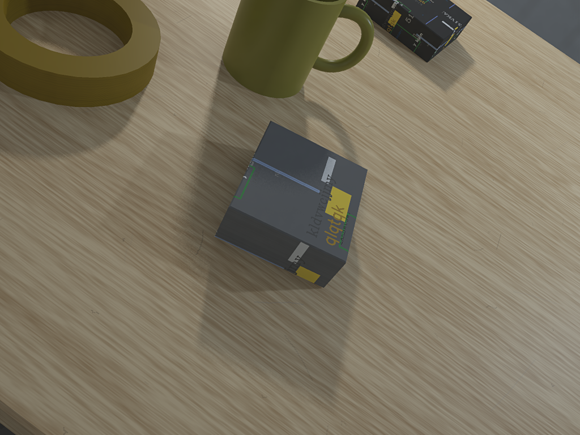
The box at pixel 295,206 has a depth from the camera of 29 centimeters.
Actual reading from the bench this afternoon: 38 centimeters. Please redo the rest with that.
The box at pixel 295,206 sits 38 centimeters from the camera.
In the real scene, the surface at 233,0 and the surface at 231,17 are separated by 3 centimeters, point to point.
